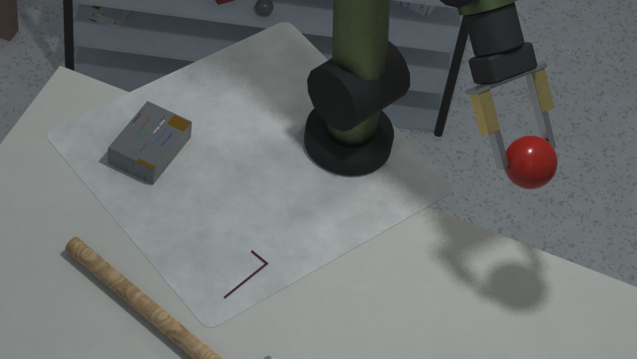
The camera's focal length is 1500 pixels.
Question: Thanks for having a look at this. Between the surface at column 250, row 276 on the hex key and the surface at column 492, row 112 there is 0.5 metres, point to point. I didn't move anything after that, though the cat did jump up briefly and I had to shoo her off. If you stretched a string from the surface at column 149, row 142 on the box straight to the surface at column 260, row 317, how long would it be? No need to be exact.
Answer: 0.4 metres

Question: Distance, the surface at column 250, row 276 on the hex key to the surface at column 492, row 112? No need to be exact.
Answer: 0.5 metres

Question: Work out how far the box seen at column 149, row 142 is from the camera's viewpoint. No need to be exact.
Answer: 2.6 metres

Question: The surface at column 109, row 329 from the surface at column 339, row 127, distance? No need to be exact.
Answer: 0.5 metres

